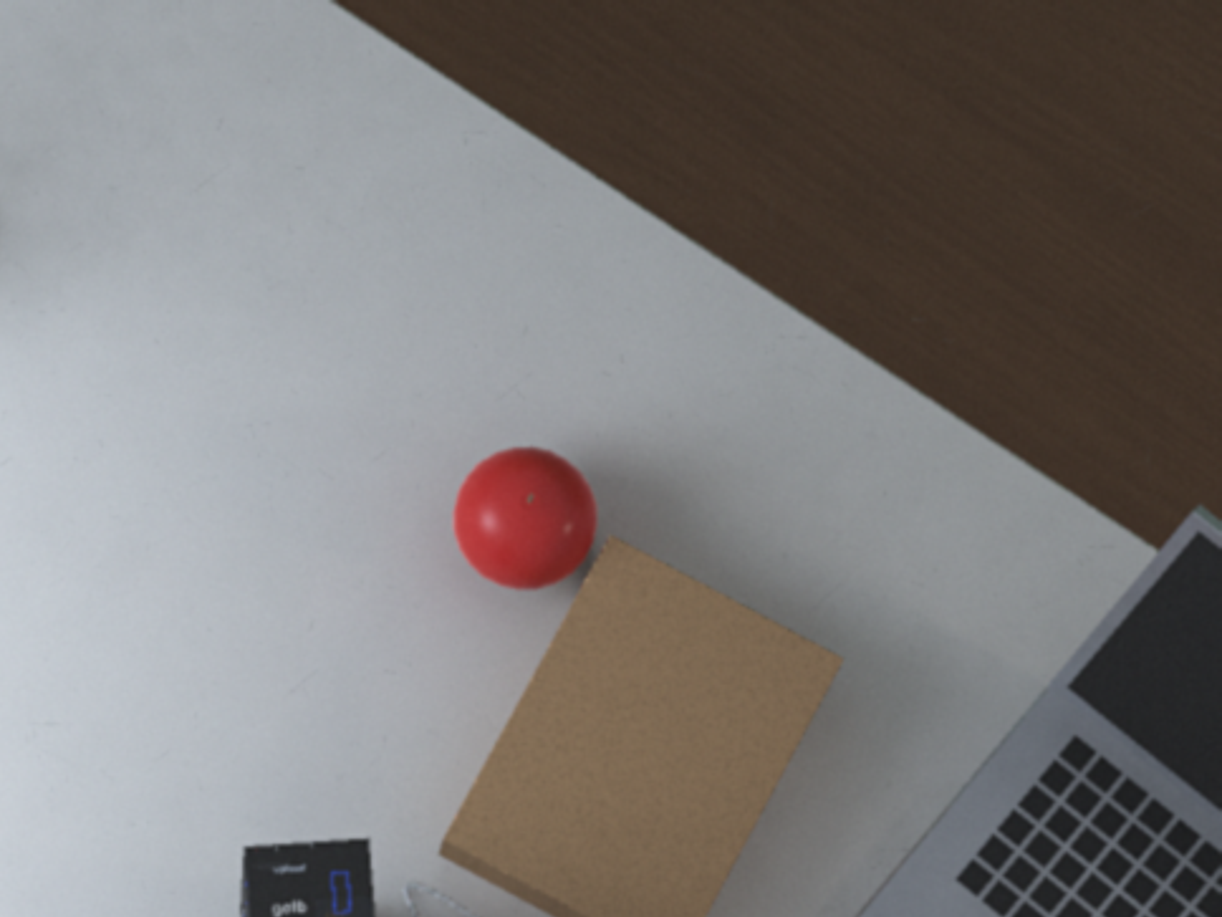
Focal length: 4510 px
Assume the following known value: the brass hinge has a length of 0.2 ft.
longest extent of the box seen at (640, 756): 0.7 ft
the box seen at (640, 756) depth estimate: 8.4 ft
